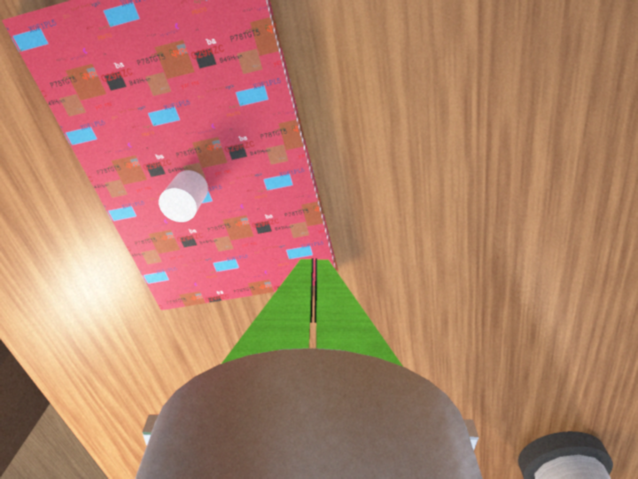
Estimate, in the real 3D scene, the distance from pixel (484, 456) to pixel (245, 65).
468mm
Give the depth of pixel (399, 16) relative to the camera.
251mm
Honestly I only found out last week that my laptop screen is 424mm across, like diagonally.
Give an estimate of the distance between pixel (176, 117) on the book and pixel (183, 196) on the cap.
51mm
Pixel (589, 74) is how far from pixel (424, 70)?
102mm
